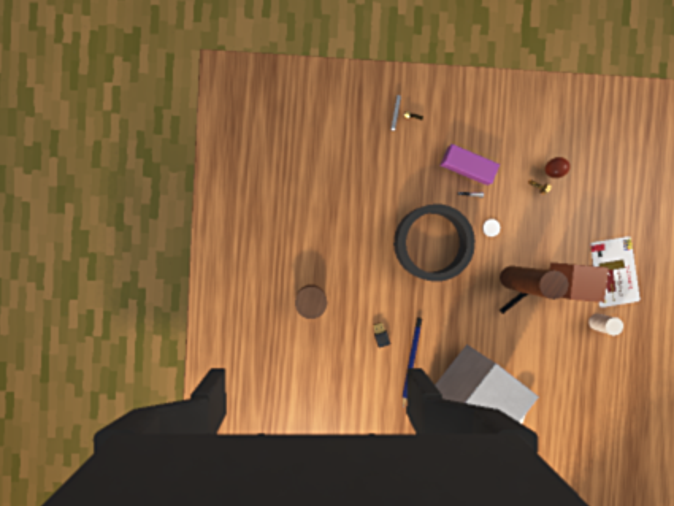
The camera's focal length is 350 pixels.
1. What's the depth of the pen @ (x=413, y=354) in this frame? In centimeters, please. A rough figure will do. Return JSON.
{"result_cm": 46}
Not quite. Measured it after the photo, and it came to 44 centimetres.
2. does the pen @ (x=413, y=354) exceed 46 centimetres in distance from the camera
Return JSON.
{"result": false}
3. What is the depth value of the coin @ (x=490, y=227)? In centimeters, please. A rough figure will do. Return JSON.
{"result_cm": 45}
